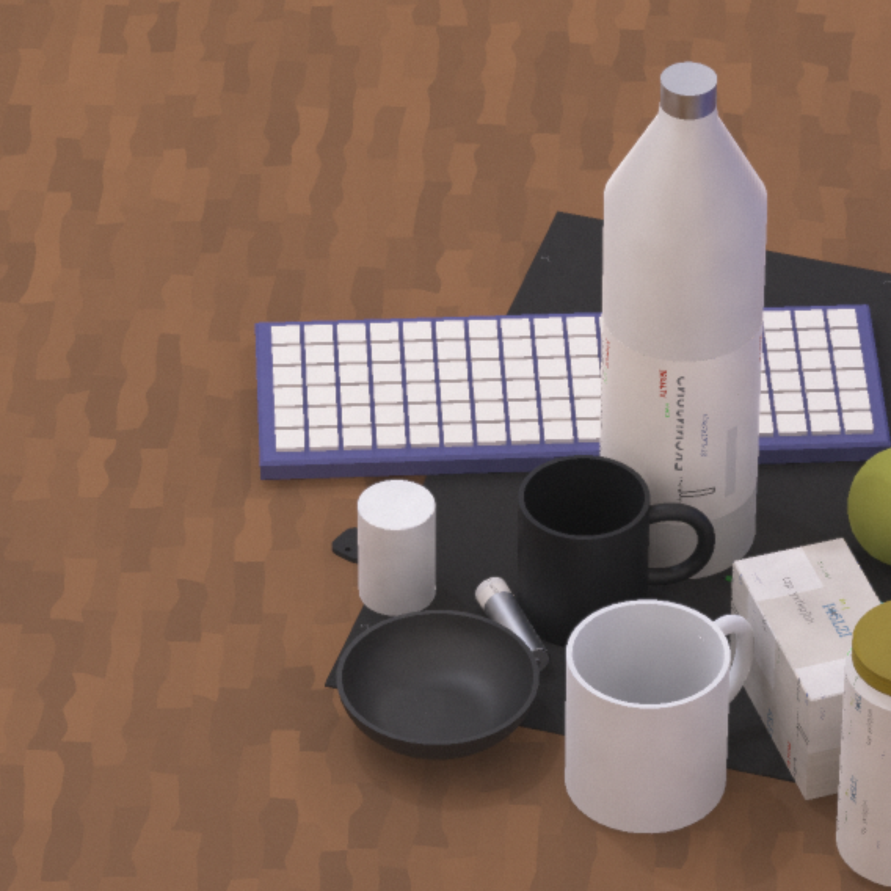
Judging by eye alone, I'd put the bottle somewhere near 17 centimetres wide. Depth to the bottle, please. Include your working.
Real size ≈ 8.6 cm
Opposite edges: (603, 318), (761, 322)
Apparent size = √((761 − 603)² + (322 − 318)²) = 158 px
Focal length ≈ 6100 px
Distance = focal length × real size ÷ apparent size = 6100 × 8.6 ÷ 158 = 332.0 cm
